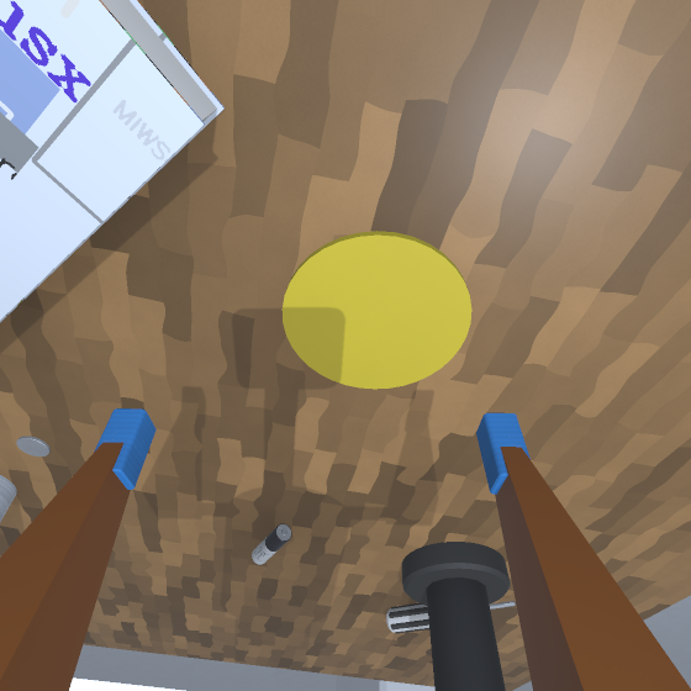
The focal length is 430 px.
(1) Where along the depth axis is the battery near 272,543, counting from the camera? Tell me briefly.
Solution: Depth: 343 millimeters.
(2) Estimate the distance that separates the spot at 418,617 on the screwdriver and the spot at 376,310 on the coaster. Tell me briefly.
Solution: Close to 360 millimeters.
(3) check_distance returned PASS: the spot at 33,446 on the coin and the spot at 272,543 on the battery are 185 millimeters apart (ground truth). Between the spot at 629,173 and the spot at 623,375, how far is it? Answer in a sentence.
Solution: I get 112 millimeters.
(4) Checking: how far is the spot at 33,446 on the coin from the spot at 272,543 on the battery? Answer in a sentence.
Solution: No need to estimate: it's 185 millimeters.
